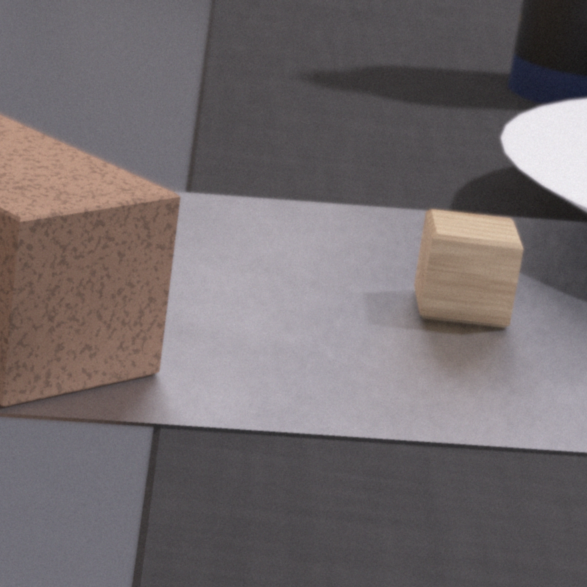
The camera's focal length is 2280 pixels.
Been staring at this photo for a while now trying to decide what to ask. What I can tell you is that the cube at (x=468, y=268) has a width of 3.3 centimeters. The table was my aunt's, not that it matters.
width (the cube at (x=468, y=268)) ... 3.3 centimeters
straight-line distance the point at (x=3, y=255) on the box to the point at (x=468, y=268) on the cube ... 18.4 centimeters
